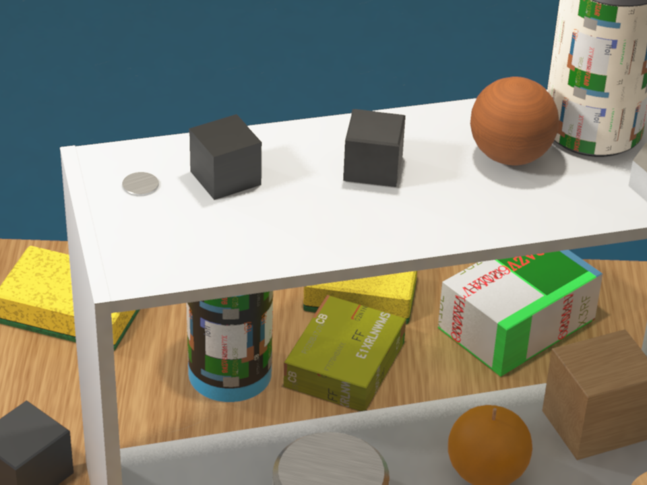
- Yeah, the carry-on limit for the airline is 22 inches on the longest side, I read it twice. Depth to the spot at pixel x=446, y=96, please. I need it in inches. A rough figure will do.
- 111 inches or so.
